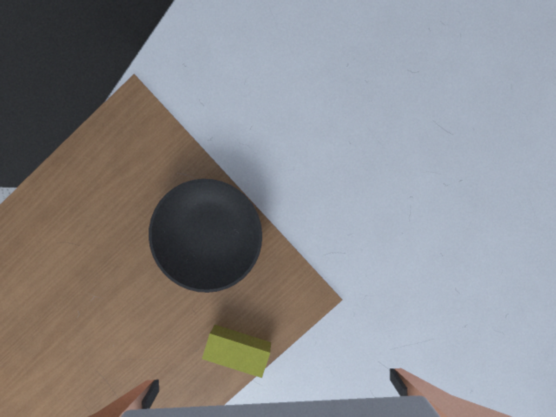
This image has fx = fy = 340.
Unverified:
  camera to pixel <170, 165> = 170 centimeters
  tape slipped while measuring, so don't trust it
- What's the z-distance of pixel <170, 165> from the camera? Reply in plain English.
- Along the camera's viewing axis, pixel <170, 165> is 35.7 centimeters out.
